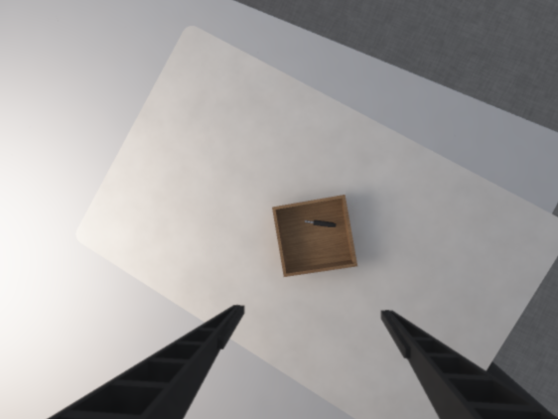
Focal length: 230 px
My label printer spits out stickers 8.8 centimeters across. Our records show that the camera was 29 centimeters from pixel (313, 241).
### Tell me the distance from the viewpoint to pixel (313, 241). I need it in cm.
29 centimeters

